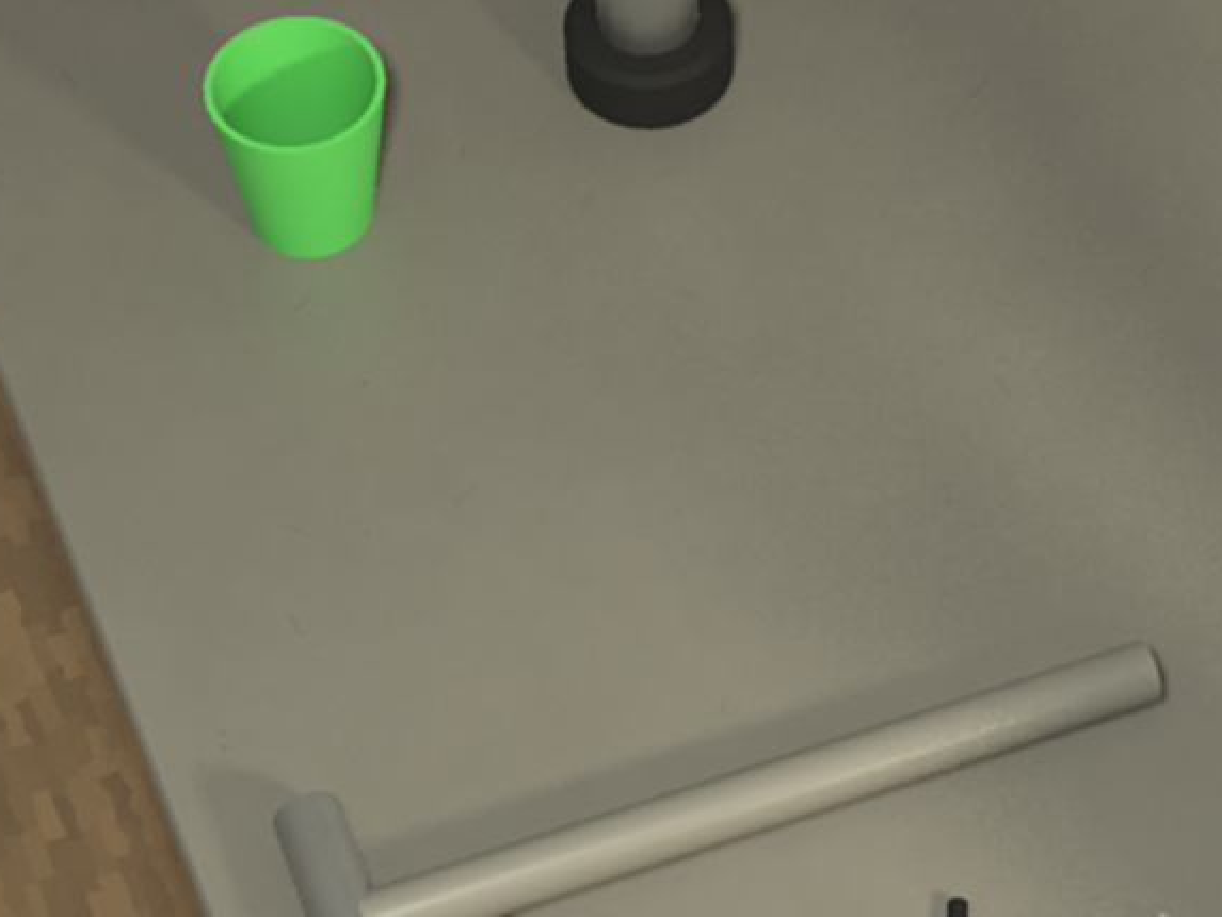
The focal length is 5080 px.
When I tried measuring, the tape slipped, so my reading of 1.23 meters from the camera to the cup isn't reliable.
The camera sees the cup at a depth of 2.13 meters.
